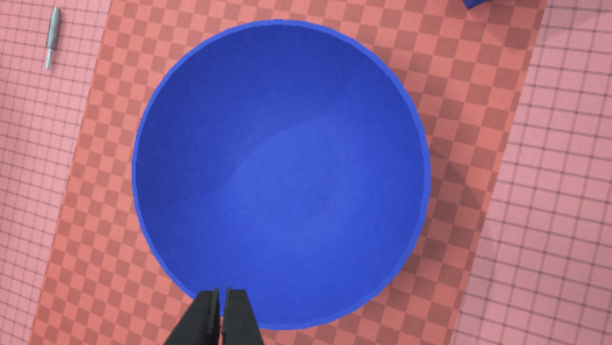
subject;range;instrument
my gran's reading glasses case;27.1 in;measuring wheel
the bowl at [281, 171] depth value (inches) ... 10.3
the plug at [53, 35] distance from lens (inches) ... 11.5
